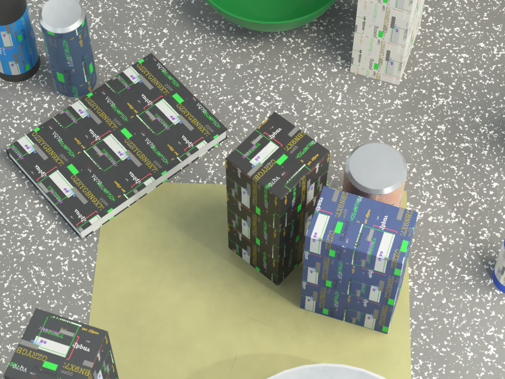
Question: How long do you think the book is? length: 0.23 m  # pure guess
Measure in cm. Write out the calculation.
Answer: Distance from the camera ≈ 148.3 cm
Edges: (42, 195), (189, 91)
Size in the image = sqrt((189 - 42)^2 + (195 - 91)^2) = 180 px
Focal length ≈ 1260 px
Real size = distance from the camera * size in the image / focal length = 148.3 * 180 / 1260 = 21.2 cm
